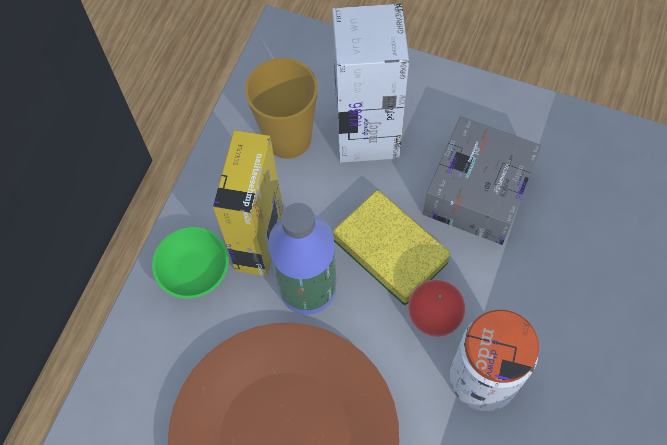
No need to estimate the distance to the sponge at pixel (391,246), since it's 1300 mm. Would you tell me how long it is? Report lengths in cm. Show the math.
Depth ≈ 130.0 cm, as given
Edges: (353, 211), (428, 280)
Size in the image = √((428 − 353)² + (280 − 211)²) = 102 px
Focal length ≈ 860 px
Real size = depth × size in the image ÷ focal length = 130.0 × 102 ÷ 860 = 15.4 cm
